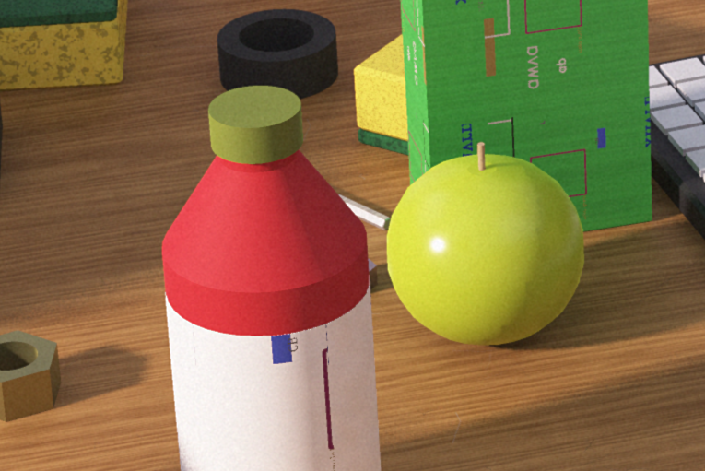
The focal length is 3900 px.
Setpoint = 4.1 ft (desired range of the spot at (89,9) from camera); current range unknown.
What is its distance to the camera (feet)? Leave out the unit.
5.3
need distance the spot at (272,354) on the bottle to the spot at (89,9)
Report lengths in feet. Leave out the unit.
1.3
